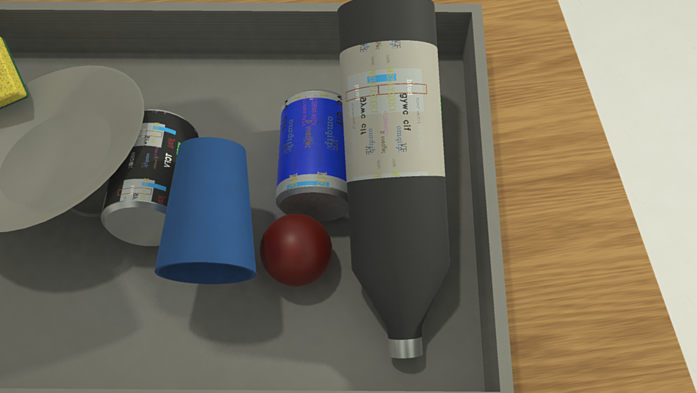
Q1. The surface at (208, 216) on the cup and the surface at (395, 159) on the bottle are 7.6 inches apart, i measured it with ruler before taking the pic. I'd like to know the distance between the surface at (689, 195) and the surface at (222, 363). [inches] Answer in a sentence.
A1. The straight-line distance between the surface at (689, 195) and the surface at (222, 363) is 57.1 inches.

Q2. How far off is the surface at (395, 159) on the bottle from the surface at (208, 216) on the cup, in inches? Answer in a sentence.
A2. A string stretched from the surface at (208, 216) on the cup to the surface at (395, 159) on the bottle would measure 7.6 inches.

